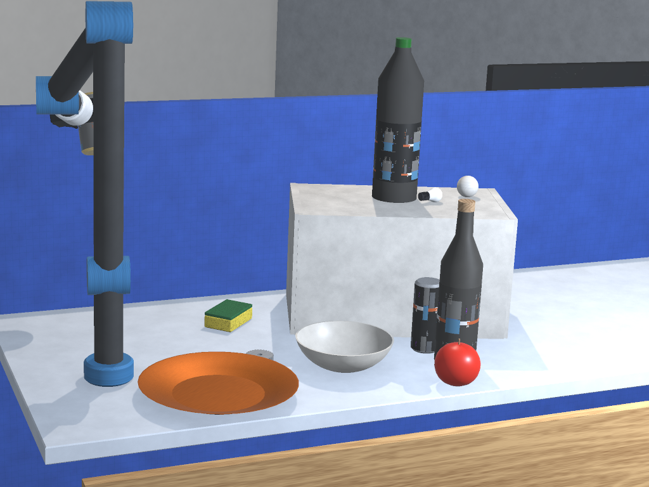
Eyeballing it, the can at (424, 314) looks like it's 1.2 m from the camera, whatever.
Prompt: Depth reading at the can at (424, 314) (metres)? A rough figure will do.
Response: Around 2.4 m

